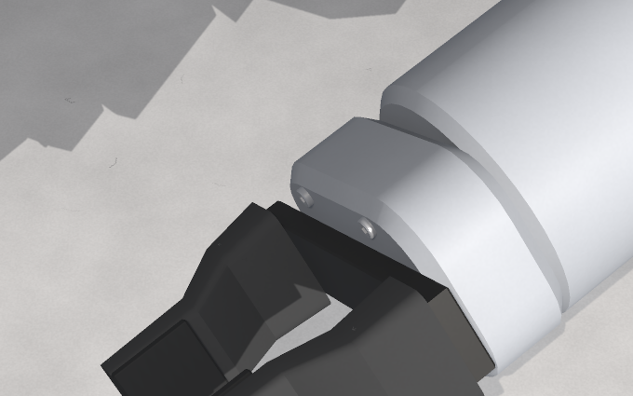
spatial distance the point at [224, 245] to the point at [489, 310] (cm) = 7.9
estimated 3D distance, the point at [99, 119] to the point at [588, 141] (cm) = 26.8
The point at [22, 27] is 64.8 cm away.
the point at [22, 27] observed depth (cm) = 64.8
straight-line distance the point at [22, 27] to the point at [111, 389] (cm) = 17.2
